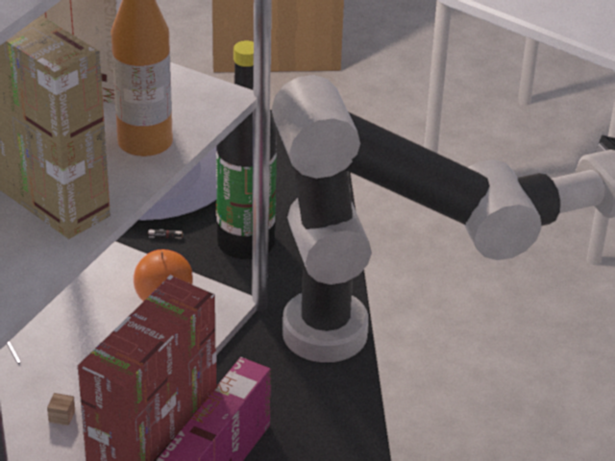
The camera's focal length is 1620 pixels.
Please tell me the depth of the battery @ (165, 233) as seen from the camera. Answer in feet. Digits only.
7
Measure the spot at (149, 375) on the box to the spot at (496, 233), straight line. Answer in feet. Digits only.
1.4
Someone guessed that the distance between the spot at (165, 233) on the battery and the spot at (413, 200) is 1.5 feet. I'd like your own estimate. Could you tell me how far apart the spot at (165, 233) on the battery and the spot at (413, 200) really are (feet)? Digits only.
1.4
